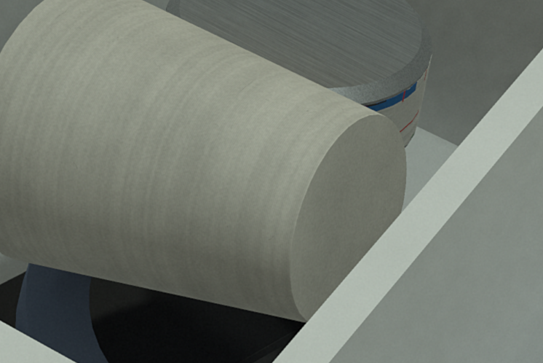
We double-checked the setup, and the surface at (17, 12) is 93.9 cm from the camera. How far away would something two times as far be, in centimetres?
187.8

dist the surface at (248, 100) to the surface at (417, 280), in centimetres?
11.8

